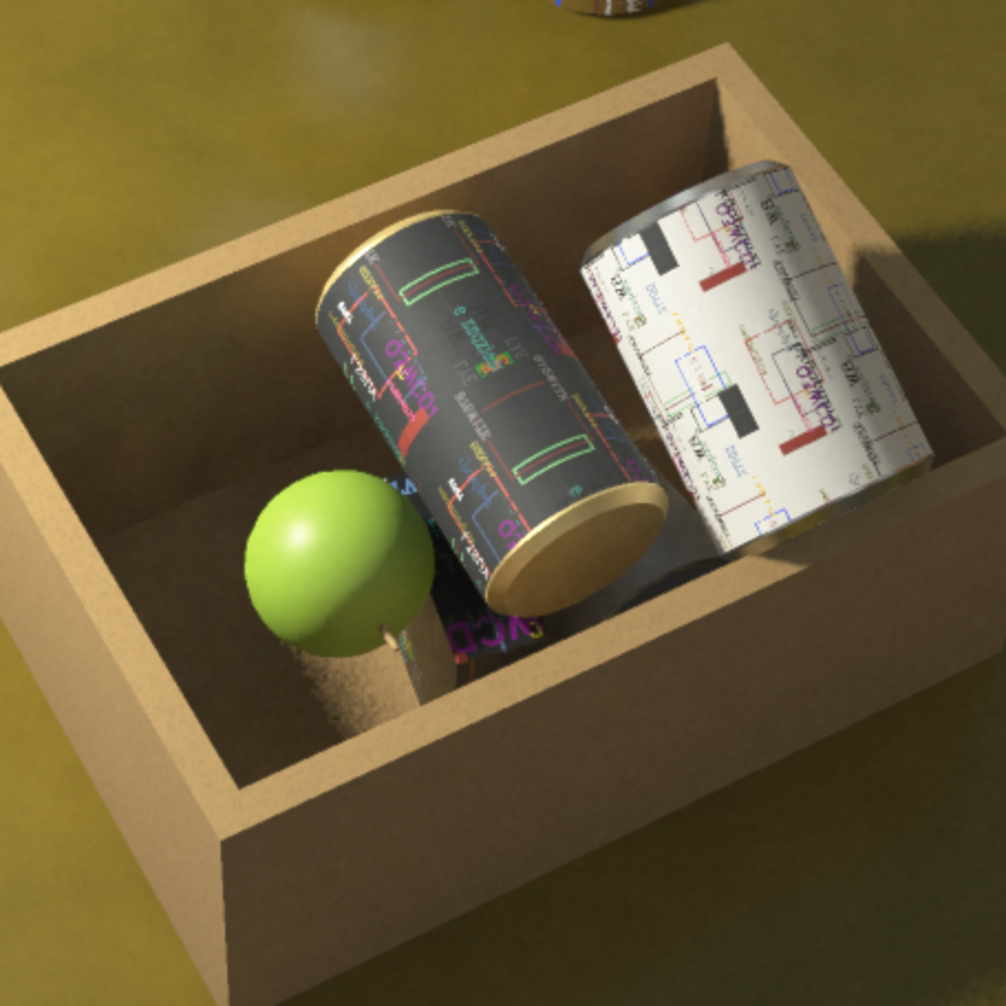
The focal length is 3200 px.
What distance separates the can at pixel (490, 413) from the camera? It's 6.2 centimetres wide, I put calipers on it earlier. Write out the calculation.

Real size = 6.2 cm (from the question)
Endpoints: (402, 467), (574, 356)
Apparent size = √((574 − 402)² + (467 − 356)²) = 205 px
Distance = focal length × real size / apparent size = 3200 × 6.2 / 205 = 96.8 cm
